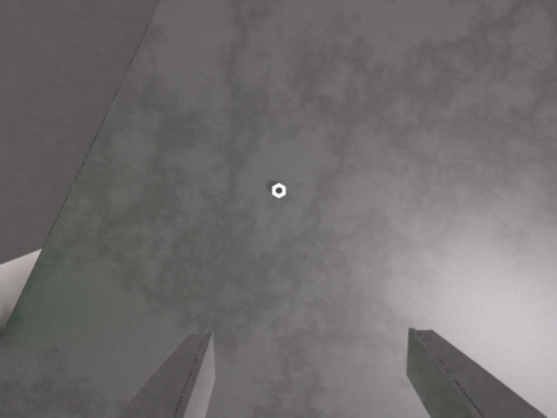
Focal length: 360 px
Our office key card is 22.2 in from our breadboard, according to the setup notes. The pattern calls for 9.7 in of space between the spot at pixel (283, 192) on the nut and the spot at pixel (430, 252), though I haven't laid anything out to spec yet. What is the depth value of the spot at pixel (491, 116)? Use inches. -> 14.9 in
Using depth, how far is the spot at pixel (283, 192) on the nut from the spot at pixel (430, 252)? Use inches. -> 6.9 in
